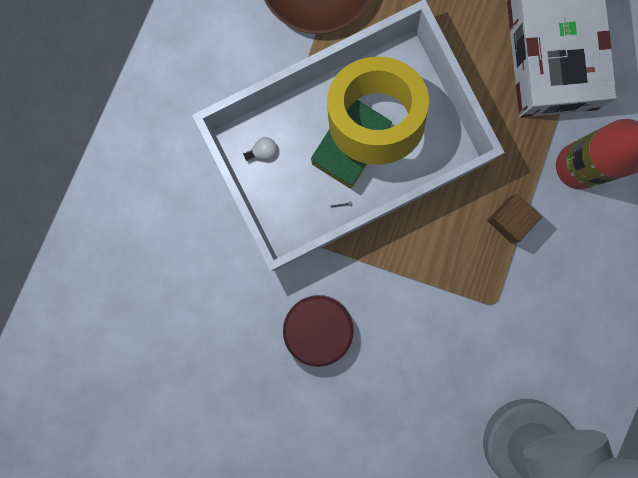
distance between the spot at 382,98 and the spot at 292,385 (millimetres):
375
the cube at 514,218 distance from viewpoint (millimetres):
814
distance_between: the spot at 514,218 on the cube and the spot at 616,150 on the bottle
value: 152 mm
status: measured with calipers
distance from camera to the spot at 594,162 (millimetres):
737
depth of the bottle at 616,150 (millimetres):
696
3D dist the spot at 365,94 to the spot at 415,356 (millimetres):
326
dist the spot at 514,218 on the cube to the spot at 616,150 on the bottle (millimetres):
152
